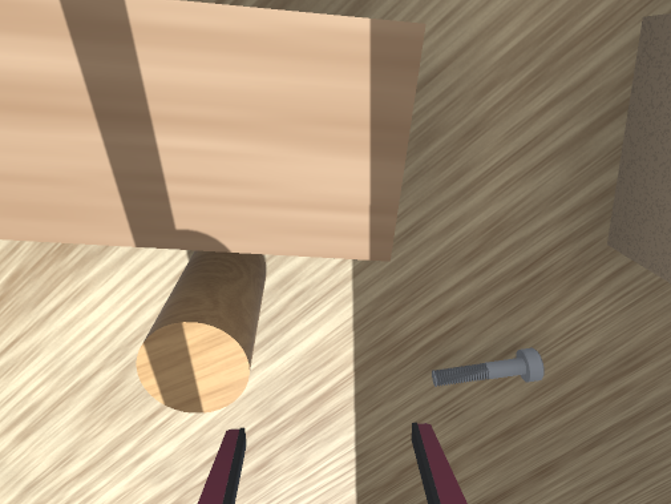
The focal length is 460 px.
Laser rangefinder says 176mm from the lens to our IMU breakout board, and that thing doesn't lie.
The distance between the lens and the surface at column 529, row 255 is 152mm.
